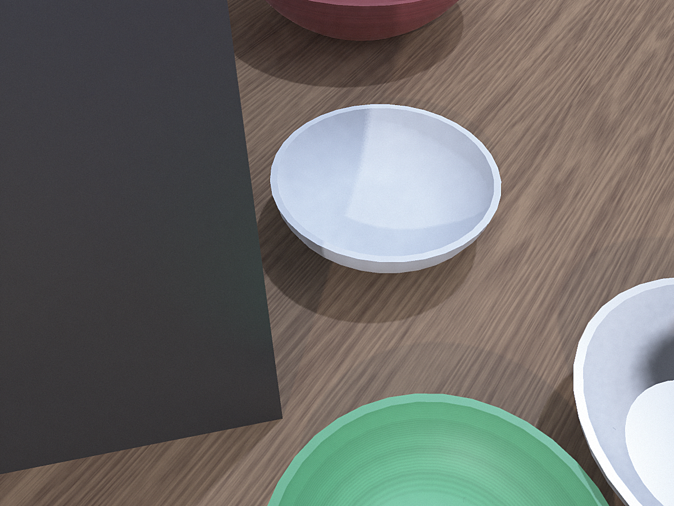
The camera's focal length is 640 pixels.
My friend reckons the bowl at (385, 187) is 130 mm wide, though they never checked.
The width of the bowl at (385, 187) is 97 mm.
